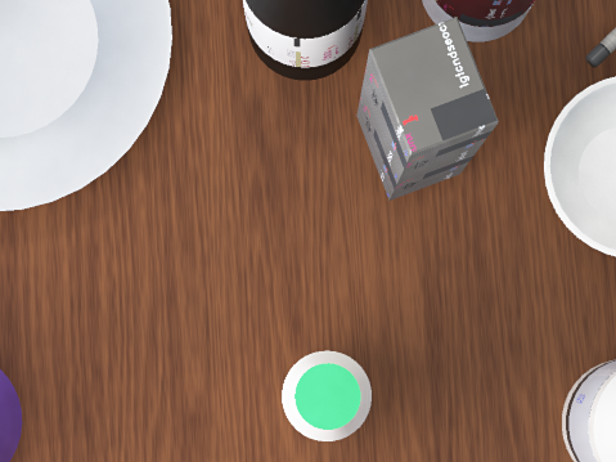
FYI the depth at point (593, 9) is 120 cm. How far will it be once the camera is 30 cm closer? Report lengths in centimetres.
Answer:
90 cm
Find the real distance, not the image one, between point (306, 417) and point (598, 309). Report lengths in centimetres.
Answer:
23.8 cm
